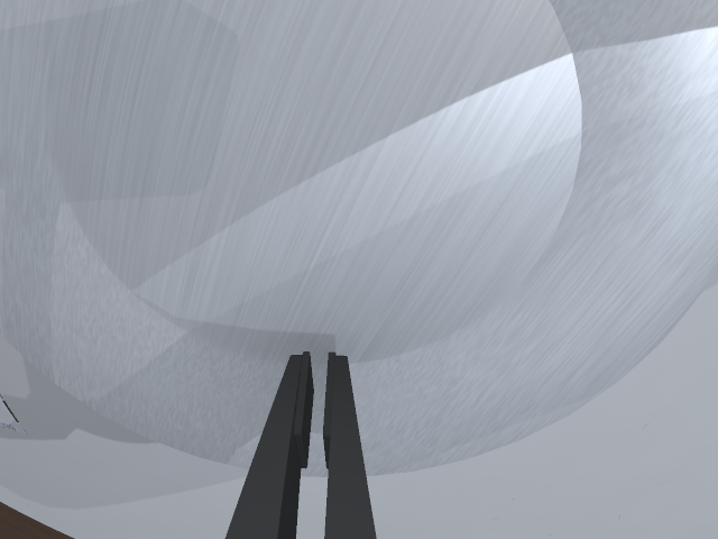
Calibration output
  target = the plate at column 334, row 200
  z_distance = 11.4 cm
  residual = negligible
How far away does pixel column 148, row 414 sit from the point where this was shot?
15.1 cm from the camera.
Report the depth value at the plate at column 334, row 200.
From what you told me, 11.4 cm.
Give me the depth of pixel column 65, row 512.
26.7 cm from the camera.
